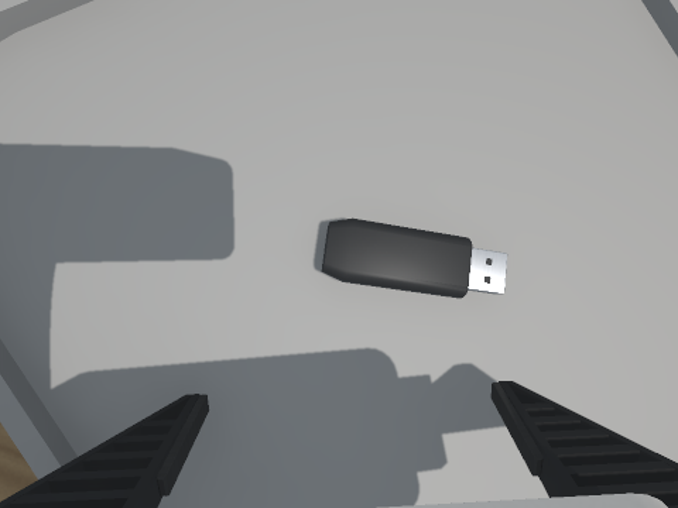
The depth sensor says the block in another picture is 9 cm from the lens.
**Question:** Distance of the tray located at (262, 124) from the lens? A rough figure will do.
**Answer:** 13 cm

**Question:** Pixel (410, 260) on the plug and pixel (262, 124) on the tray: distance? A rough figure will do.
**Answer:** 6 cm

